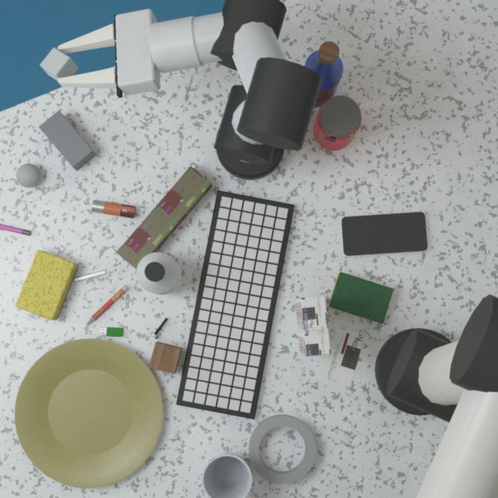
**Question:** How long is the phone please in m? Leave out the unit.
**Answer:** 0.14

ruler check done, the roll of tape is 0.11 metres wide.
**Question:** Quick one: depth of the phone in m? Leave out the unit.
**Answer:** 1.6

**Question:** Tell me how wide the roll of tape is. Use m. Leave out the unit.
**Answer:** 0.11

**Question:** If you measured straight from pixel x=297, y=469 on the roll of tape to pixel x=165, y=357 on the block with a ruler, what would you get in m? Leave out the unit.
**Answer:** 0.29

